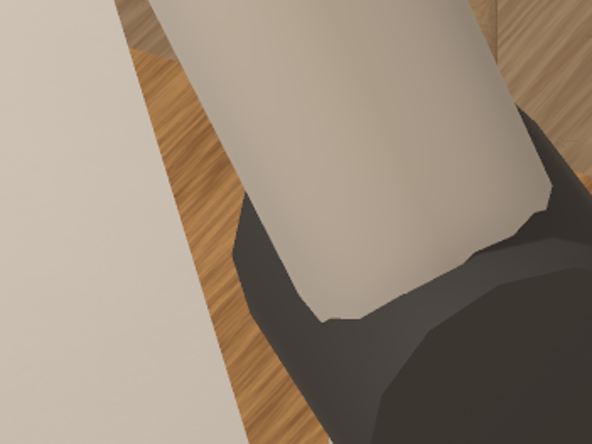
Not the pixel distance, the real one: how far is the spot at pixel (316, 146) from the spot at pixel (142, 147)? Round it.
16 inches
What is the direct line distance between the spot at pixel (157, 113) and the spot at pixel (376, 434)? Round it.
19 inches
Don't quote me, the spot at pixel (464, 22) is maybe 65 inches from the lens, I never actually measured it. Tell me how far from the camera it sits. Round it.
42 inches
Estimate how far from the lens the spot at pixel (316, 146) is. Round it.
42 inches
